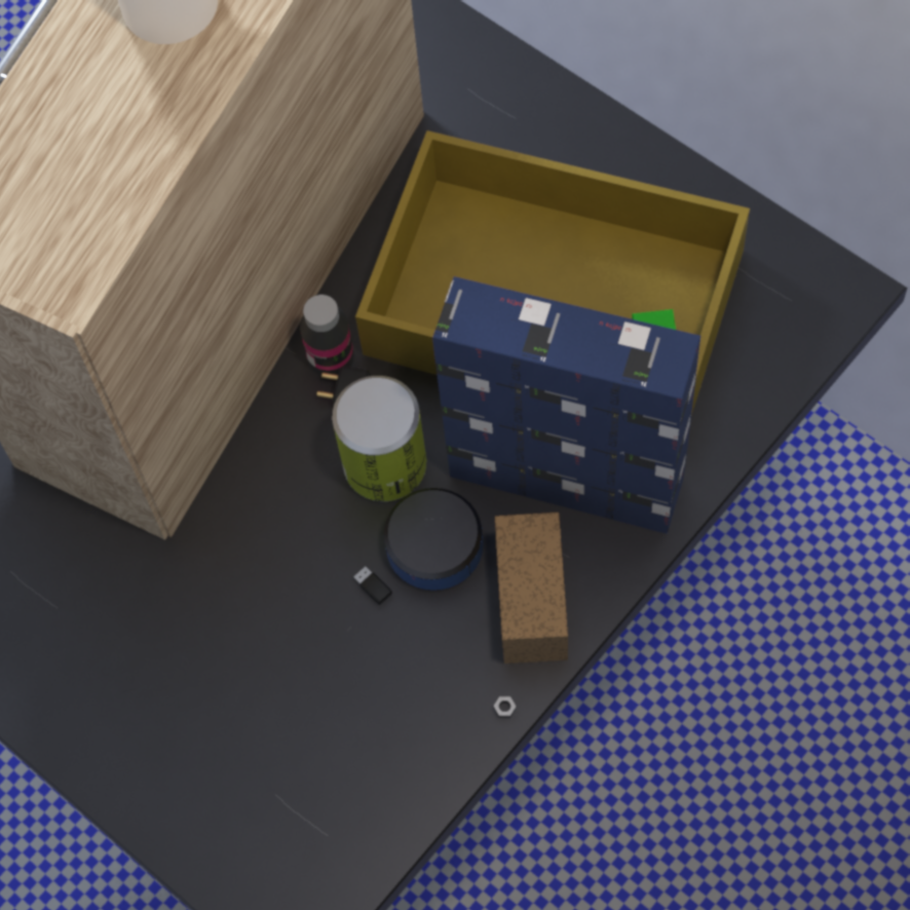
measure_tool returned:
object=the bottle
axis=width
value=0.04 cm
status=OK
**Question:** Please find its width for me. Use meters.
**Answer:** Roughly 0.04 m. The 0.04 cm figure must have the wrong number or unit.

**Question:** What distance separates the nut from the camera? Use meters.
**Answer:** 1.82 m

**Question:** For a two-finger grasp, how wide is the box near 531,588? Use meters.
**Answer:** 0.05 m

